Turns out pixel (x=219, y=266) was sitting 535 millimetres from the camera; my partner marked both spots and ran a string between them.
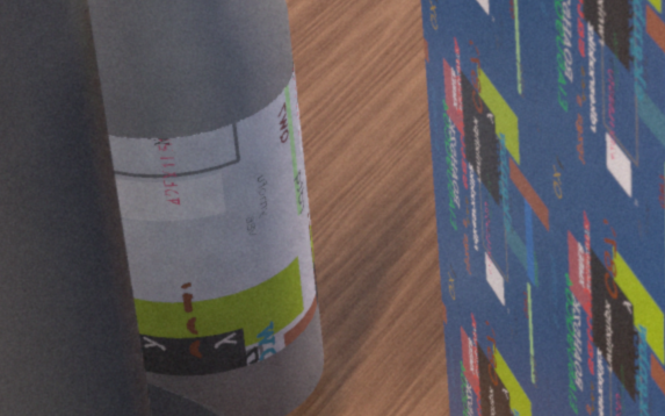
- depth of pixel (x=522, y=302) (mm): 465
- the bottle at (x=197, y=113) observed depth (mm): 514
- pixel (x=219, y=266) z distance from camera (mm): 535
